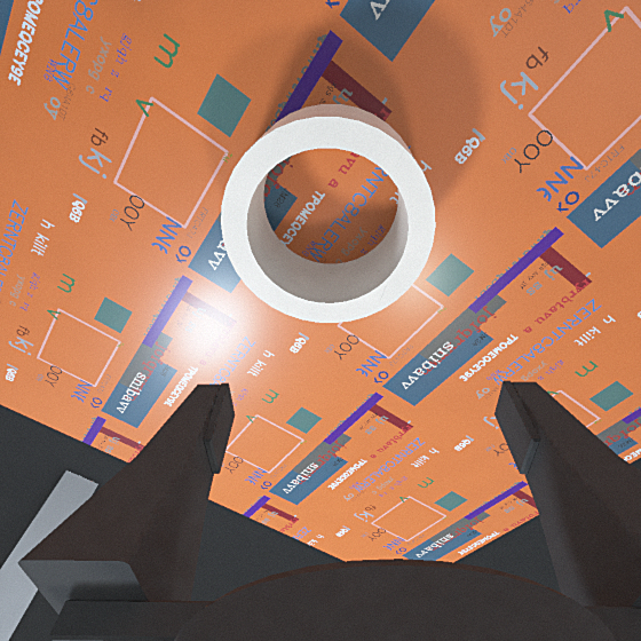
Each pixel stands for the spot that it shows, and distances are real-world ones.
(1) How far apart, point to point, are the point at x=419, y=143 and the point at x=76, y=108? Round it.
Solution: 18 centimetres
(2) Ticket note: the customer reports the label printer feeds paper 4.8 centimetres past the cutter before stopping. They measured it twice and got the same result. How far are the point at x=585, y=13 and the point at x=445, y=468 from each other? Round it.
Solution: 31 centimetres
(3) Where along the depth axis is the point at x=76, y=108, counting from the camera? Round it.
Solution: 22 centimetres
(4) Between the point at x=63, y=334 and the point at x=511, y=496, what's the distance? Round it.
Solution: 38 centimetres
